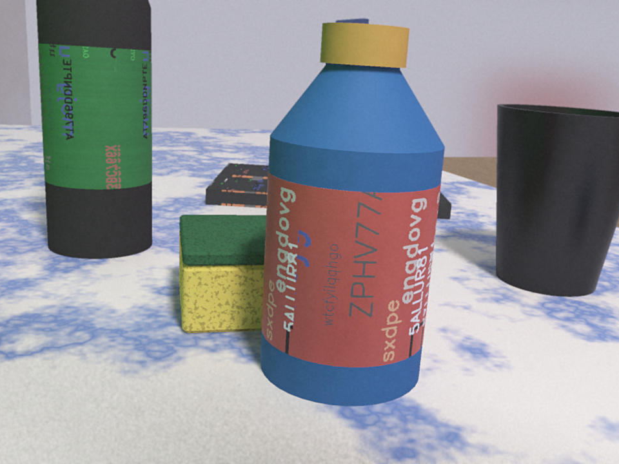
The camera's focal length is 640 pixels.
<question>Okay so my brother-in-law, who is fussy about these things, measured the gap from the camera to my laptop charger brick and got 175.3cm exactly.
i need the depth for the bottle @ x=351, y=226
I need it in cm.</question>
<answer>Roughly 20.8cm.</answer>
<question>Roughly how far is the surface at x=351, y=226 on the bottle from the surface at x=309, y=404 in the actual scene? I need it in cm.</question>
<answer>Roughly 6.5cm.</answer>
